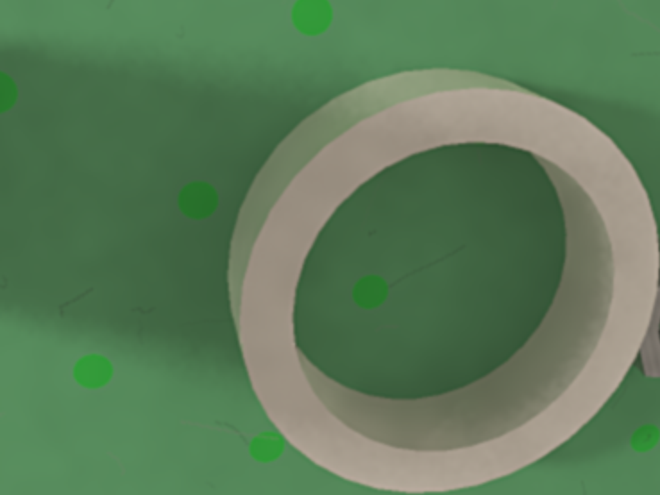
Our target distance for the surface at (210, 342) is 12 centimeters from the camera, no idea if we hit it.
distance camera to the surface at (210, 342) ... 21.5 centimeters
